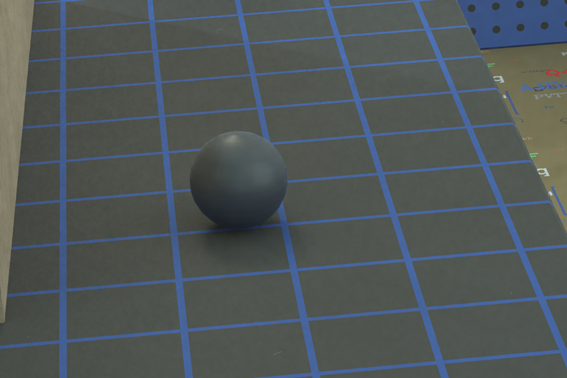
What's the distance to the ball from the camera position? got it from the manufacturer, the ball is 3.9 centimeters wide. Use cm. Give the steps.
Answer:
Real size = 3.9 cm (given)
Edges: (190, 180), (286, 180)
Size in pixels = 286 - 190 = 96 px
Focal length ≈ 2440 px
Depth = focal length · real size / size in pixels = 2440 · 3.9 / 96 = 99.1 cm
